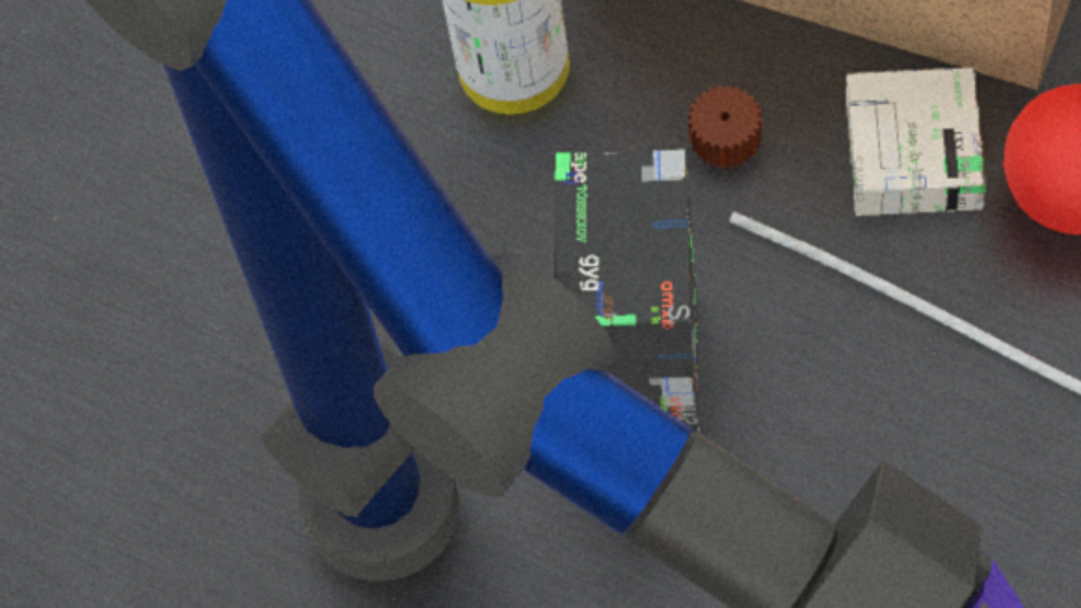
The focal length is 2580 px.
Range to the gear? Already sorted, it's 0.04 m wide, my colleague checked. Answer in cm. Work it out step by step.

True size ≈ 4.0 cm (given)
Endpoints: (689, 127), (760, 127)
Size in pixels = 760 − 689 = 71 px
Distance from the camera = focal length × true size / size in pixels = 2580 × 4.0 / 71 = 145.4 cm
